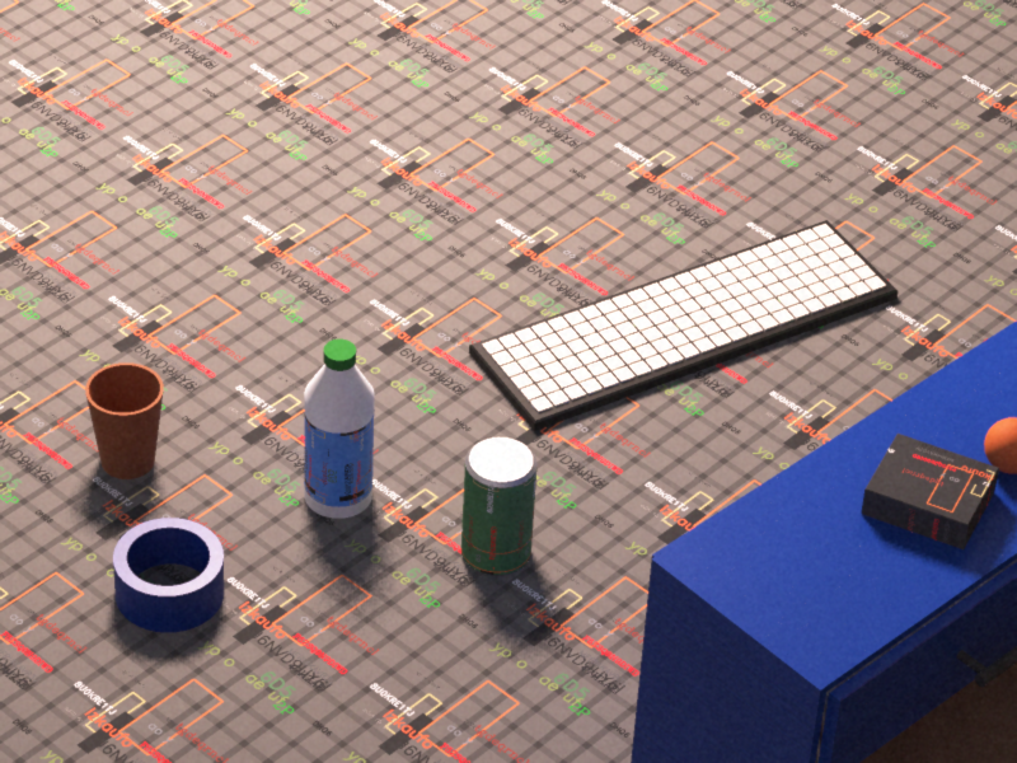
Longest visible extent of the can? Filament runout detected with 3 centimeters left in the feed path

About 13 centimeters

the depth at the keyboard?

About 332 centimeters

